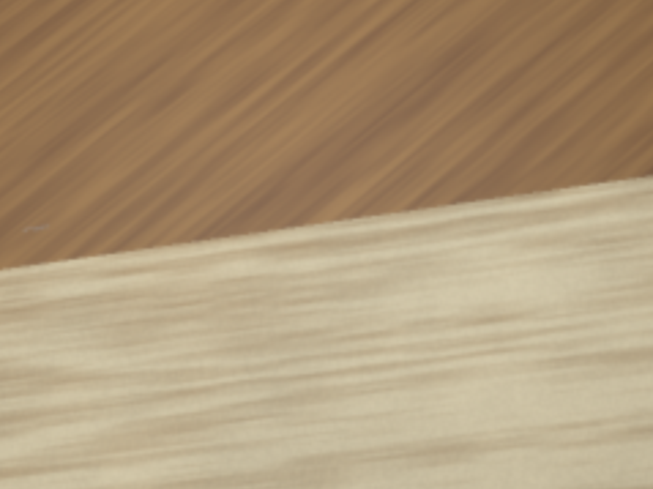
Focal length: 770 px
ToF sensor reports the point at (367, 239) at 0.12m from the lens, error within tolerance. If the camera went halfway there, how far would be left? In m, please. That comes to 0.06m.
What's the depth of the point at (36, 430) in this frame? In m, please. That's 0.12m.
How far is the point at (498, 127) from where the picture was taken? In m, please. The depth is 0.12m.
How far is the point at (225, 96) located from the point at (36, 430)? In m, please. I get 0.06m.
